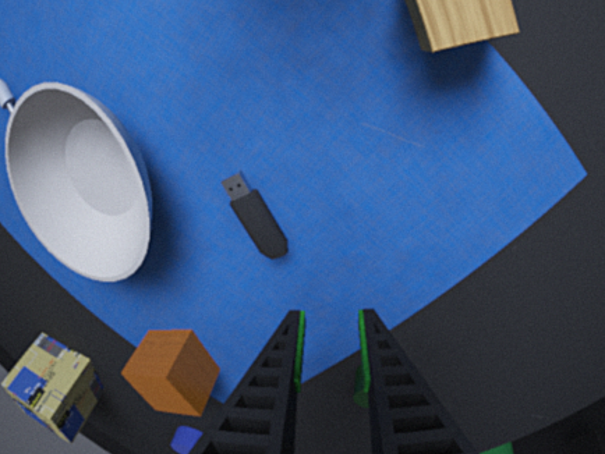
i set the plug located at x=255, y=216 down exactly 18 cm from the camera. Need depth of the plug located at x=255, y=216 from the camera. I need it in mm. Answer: 180
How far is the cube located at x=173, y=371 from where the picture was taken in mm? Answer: 224
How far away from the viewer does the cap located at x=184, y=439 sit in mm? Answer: 356
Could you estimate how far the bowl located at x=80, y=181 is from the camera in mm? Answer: 202
